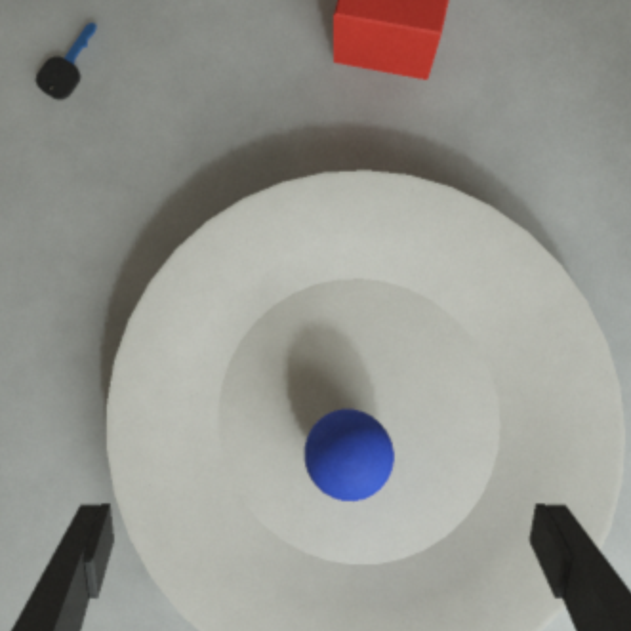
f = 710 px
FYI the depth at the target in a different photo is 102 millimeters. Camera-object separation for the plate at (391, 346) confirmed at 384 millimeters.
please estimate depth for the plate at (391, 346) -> You said it's 384 millimeters.
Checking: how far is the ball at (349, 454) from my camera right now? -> That's 335 millimeters.
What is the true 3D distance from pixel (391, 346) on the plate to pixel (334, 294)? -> 41 millimeters
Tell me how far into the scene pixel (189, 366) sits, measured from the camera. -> That's 380 millimeters.
